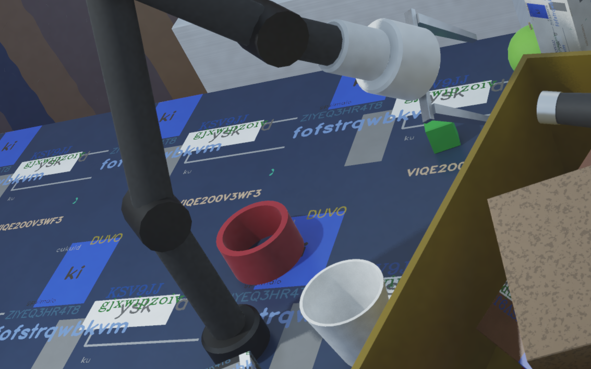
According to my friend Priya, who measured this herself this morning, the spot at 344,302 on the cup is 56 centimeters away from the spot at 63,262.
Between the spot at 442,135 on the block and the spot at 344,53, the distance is 30.6 centimeters.
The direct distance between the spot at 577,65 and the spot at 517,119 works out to 8.2 centimeters.
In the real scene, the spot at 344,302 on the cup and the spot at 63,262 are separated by 56 centimeters, point to point.
